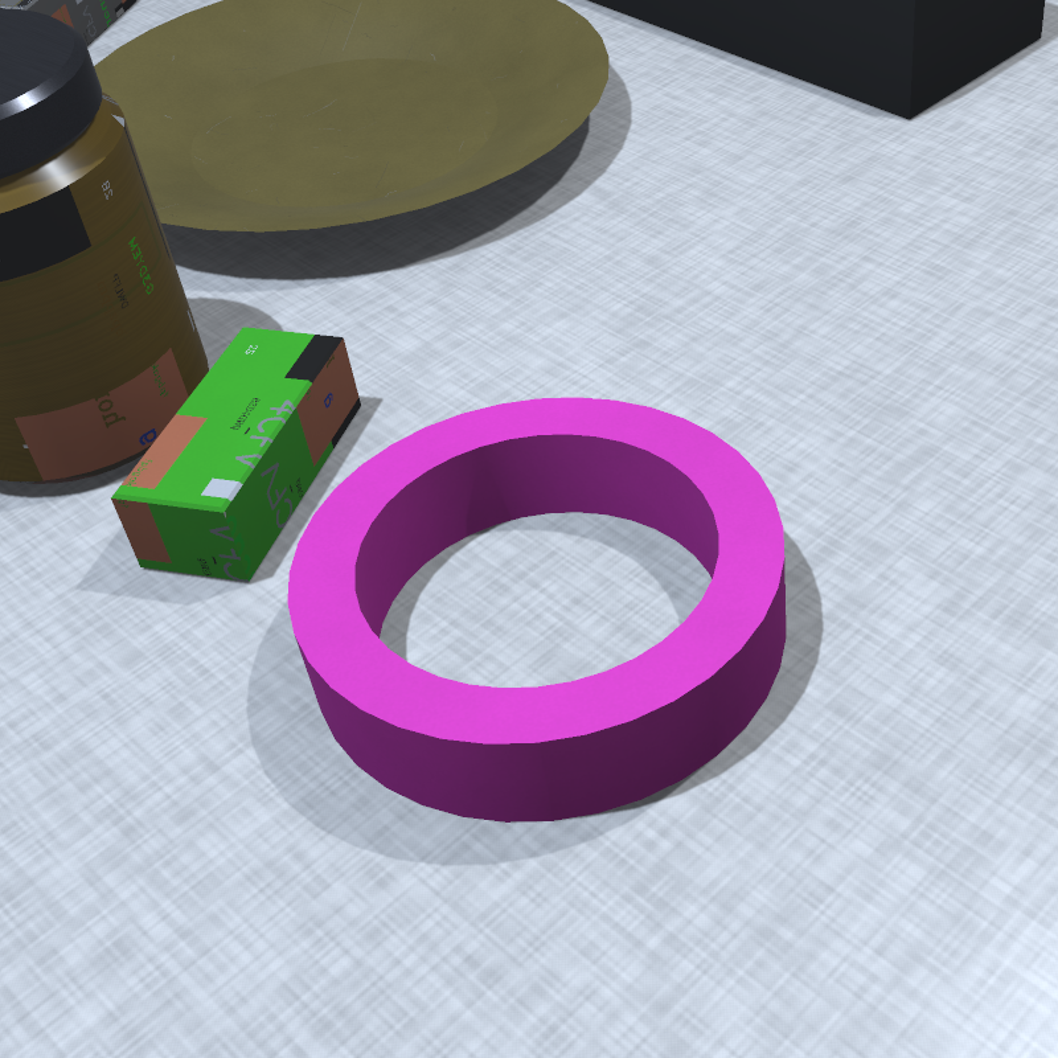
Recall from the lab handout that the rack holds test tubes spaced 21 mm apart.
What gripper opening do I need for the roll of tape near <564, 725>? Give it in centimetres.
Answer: roughly 9.8 cm
